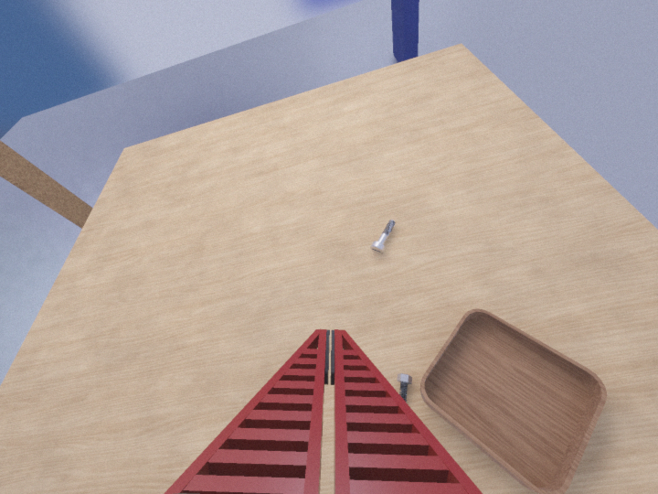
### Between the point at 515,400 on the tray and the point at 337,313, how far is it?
0.191 meters.

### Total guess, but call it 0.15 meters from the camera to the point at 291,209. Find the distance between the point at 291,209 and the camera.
0.462 meters.

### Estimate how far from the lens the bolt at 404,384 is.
0.276 meters.

